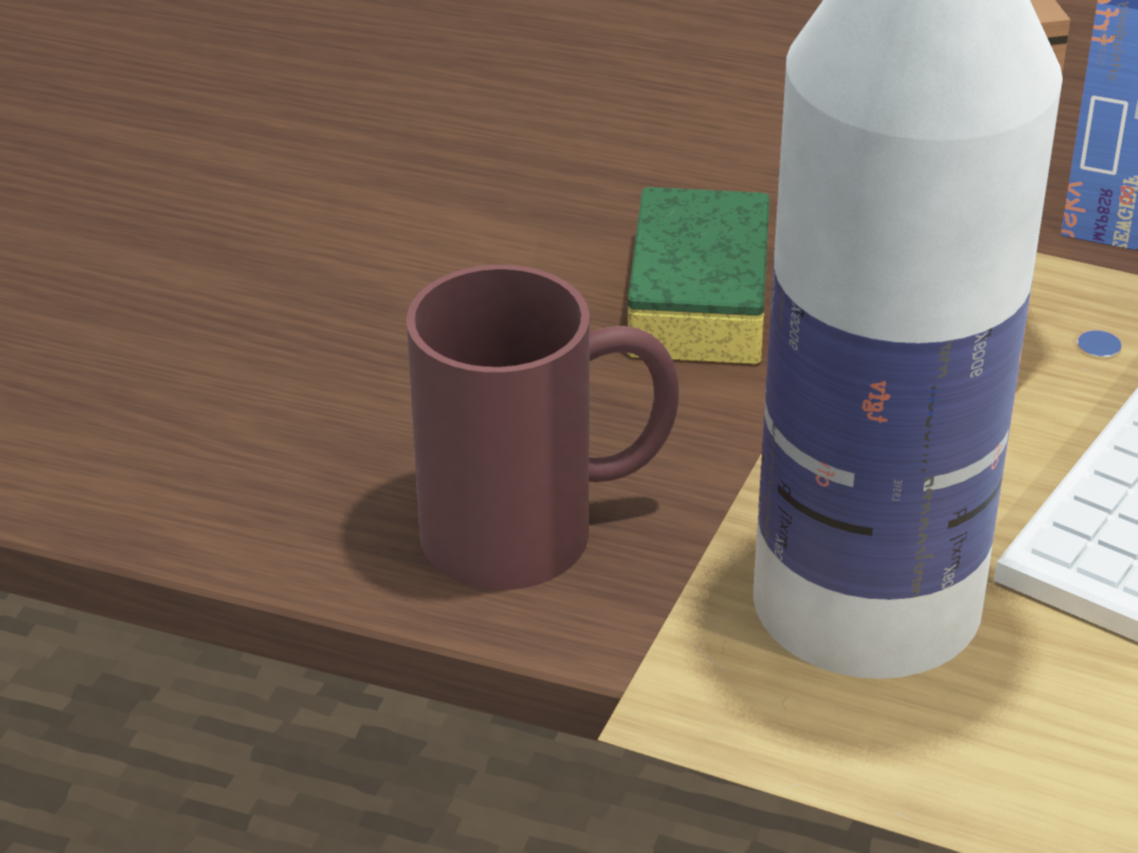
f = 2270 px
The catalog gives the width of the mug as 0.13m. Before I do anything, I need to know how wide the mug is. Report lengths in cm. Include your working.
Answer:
Real size ≈ 13.0 cm (from the question)
No estimate is needed, so the answer is 13.0 cm.
